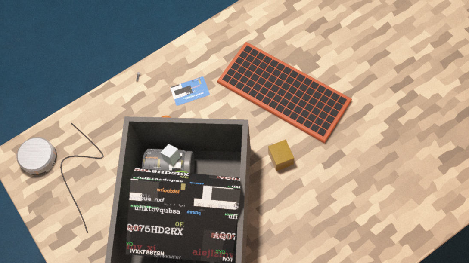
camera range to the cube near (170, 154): 129 cm
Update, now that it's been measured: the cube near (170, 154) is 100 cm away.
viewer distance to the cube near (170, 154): 100 cm
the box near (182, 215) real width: 16 cm
